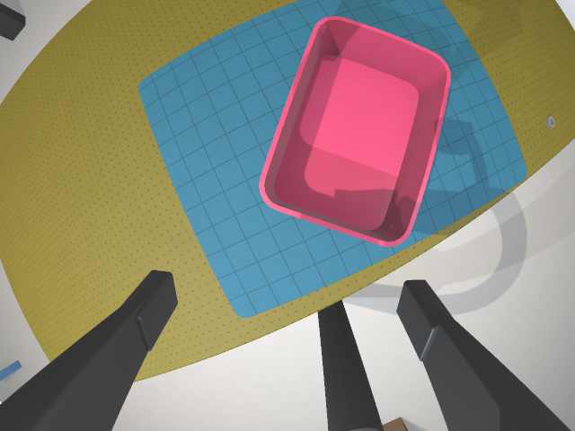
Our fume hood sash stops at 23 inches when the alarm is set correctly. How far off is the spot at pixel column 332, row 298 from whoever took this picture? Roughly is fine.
It's 12 inches away.
